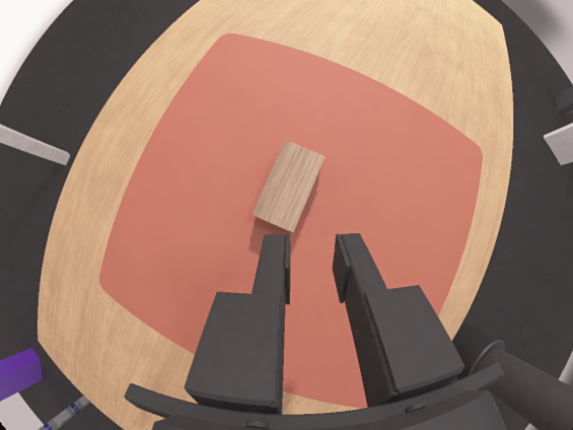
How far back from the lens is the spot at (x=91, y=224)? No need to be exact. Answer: 22 centimeters.
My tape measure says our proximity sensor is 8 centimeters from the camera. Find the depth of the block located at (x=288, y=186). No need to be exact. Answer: 20 centimeters.
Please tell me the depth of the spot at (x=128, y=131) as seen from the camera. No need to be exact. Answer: 23 centimeters.
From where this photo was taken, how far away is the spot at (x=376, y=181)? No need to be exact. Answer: 23 centimeters.
